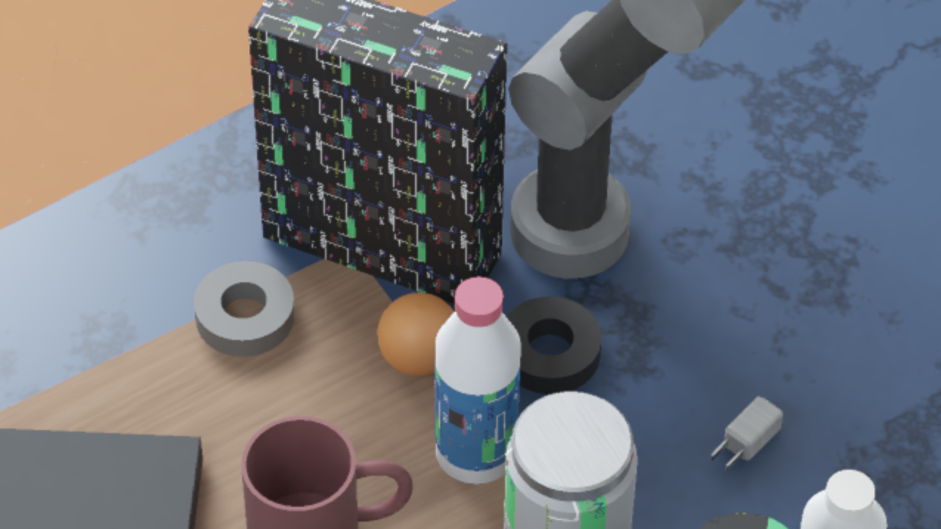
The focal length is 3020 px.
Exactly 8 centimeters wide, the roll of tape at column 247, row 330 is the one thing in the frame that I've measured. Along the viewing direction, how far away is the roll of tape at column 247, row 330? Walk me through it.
Physical size = 8.0 cm (from the question)
Opposite edges: (194, 308), (293, 308)
Apparent size = 293 - 194 = 99 px
Distance = focal length × physical size / apparent size = 3020 × 8.0 / 99 = 244.0 cm
